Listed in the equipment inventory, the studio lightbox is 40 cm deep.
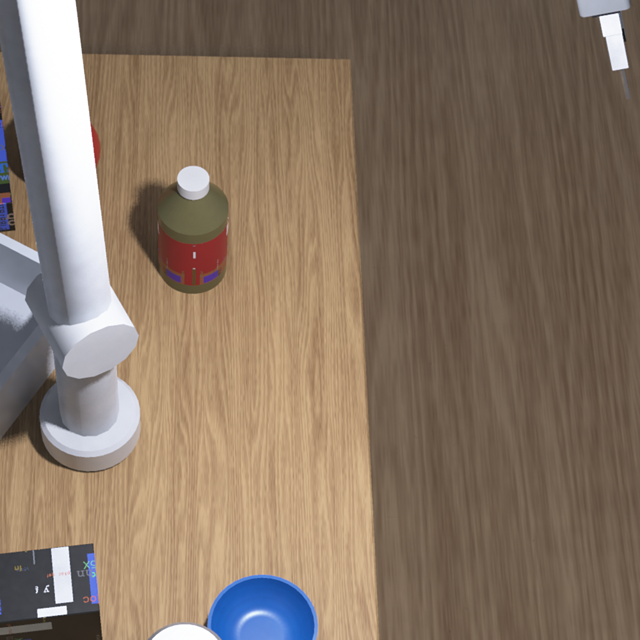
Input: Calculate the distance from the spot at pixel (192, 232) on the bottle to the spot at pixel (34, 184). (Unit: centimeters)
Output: Approximately 38 cm.
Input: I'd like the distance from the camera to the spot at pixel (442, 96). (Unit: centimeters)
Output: Approximately 274 cm.
